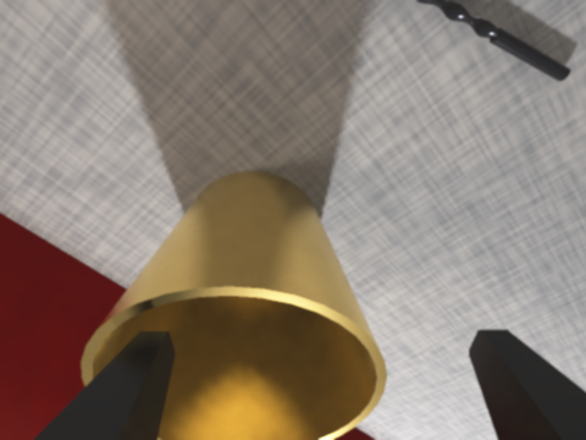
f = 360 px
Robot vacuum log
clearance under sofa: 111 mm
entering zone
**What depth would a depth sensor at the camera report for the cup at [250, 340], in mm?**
Around 168 mm.

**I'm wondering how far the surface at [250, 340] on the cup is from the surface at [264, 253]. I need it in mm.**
Around 83 mm.

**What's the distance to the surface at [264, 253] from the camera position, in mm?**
Around 100 mm.

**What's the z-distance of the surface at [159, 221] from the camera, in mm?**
Around 176 mm.

